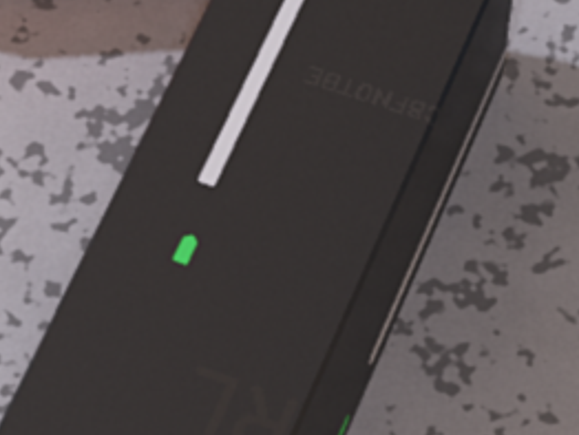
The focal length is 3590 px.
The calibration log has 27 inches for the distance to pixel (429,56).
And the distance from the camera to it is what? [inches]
27
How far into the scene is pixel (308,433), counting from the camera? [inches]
26
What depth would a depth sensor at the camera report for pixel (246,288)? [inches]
26
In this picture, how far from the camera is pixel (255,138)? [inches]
27
